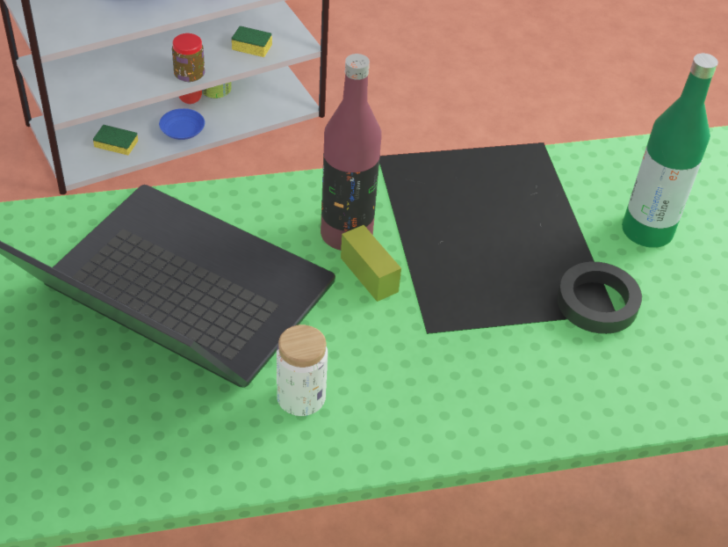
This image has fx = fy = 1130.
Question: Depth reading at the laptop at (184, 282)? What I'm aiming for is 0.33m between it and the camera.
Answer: About 1.54m

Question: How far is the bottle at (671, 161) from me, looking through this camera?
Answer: About 1.53m

